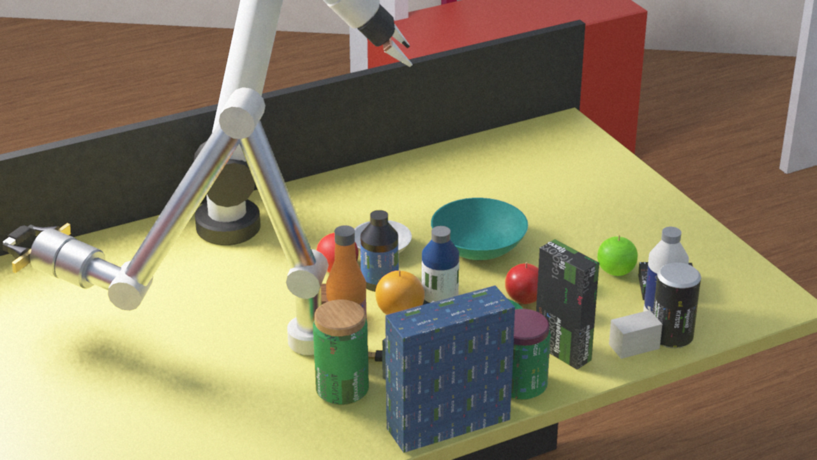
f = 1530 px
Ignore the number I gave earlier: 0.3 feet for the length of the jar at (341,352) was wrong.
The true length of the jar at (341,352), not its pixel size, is 0.5 feet.
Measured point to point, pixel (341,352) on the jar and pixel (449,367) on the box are 0.6 feet apart.
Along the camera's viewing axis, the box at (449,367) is 7 feet out.
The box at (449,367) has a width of 0.6 feet.
